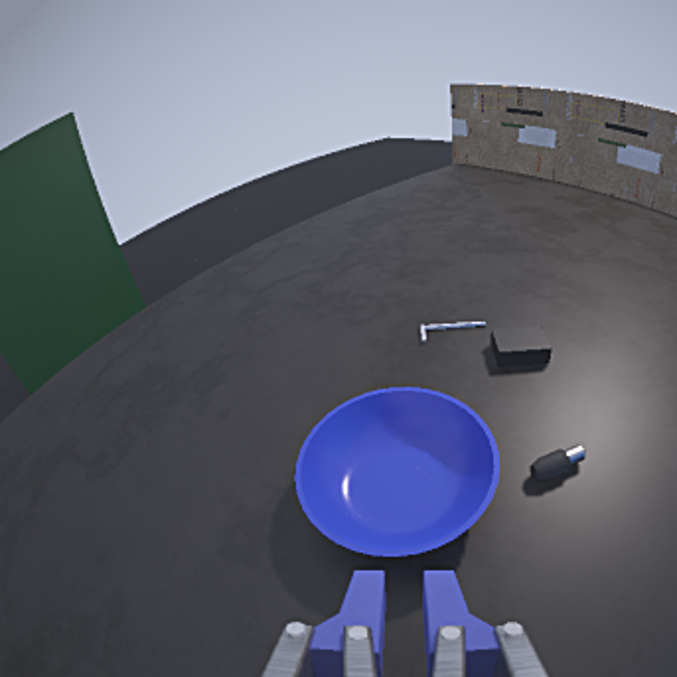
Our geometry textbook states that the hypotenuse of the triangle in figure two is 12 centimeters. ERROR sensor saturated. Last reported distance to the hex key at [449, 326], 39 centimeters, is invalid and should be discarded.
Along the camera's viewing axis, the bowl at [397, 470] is 22.1 centimeters out.
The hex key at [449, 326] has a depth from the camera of 32.3 centimeters.
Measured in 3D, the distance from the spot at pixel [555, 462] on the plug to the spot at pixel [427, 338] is 15.5 centimeters.
